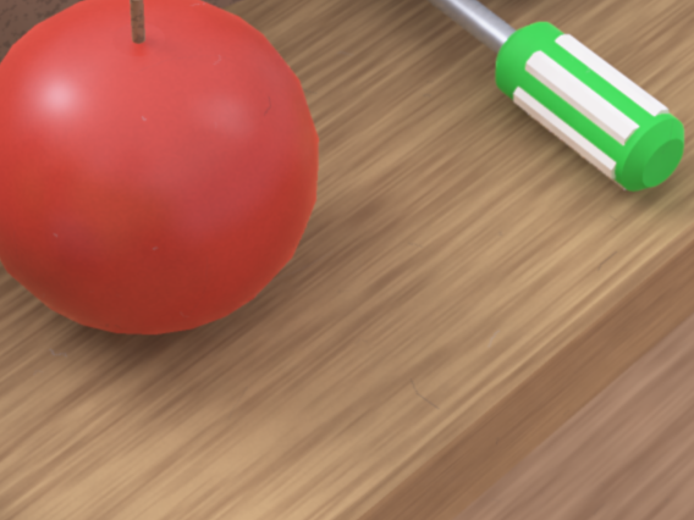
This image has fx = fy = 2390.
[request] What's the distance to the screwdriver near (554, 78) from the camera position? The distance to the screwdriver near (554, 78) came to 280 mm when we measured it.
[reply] 280 mm
